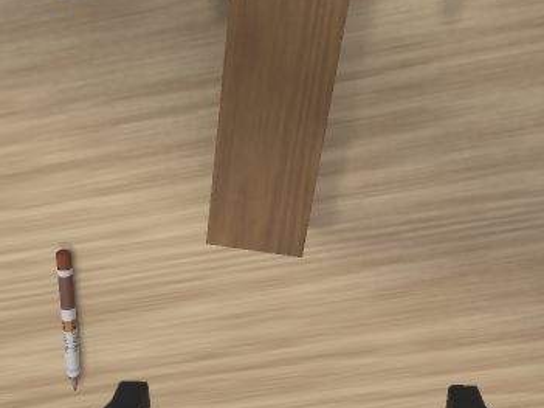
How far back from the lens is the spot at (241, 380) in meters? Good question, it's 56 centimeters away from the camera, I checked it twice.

I'll go with the given 0.56 meters.

